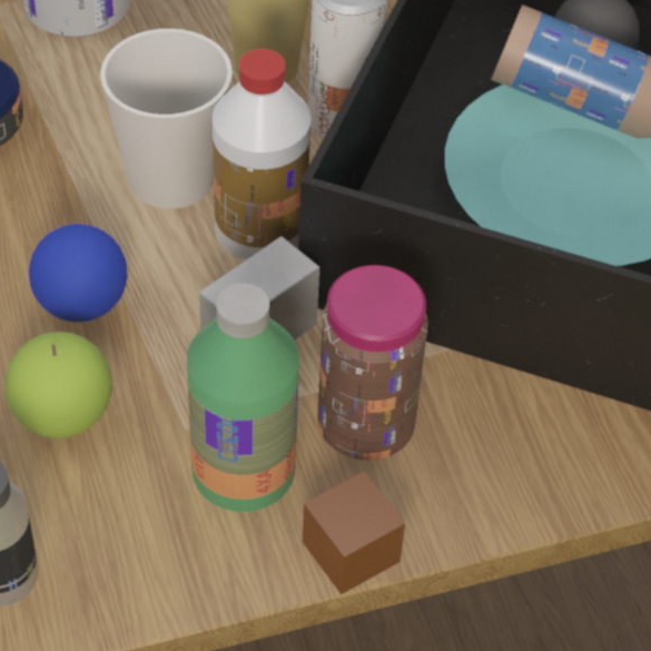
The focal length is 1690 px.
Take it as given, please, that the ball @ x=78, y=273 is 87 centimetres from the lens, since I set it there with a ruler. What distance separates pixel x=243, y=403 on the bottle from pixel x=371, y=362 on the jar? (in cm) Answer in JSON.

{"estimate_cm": 6.6}

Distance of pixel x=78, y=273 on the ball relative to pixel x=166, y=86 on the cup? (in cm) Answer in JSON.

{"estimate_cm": 14.7}

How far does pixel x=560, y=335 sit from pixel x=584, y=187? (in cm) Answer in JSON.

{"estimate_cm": 14.3}

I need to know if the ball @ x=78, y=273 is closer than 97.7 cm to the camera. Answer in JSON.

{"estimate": true}

